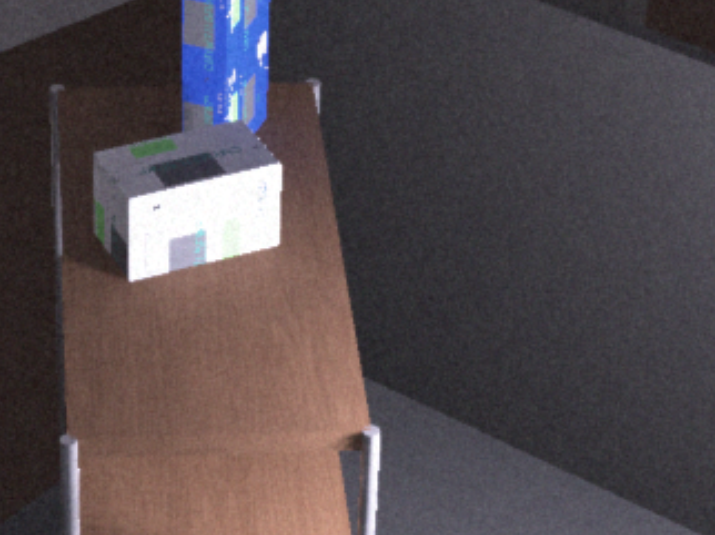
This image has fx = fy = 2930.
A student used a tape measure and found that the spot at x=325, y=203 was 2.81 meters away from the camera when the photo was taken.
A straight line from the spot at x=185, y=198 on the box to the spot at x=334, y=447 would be 0.29 meters long.
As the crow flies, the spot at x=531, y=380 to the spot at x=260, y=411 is 0.96 meters.
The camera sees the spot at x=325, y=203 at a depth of 2.81 meters.
